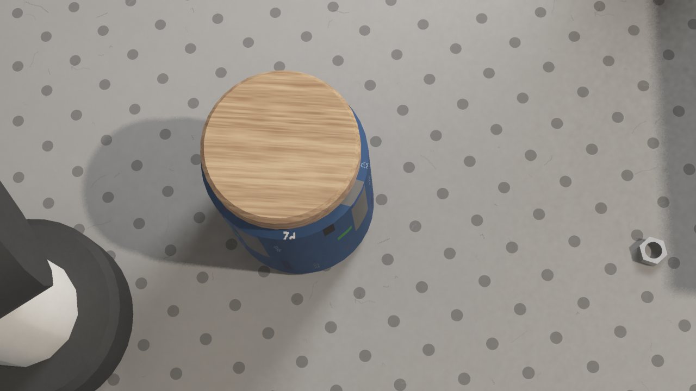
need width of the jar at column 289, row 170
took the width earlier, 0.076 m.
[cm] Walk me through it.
Actual size ≈ 7.6 cm (from the question)
So the width is 7.6 cm.
